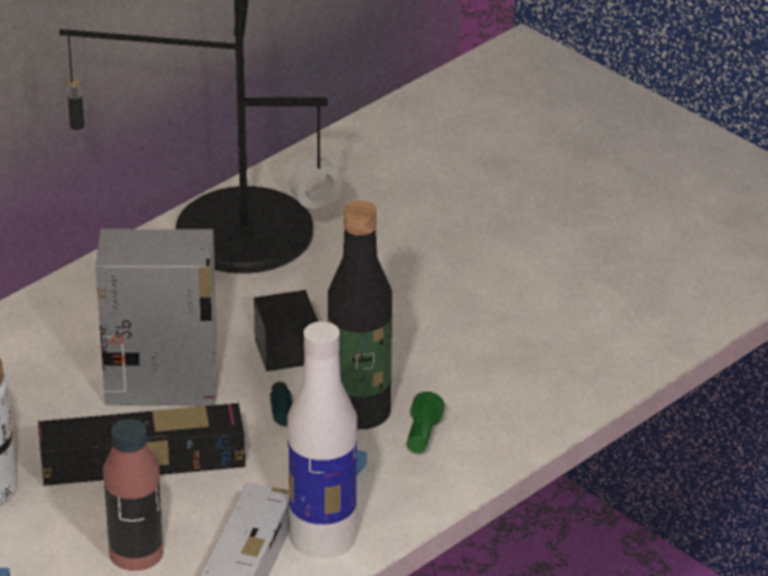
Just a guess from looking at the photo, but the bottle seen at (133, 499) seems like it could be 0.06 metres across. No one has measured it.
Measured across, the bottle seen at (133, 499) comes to 0.05 metres.
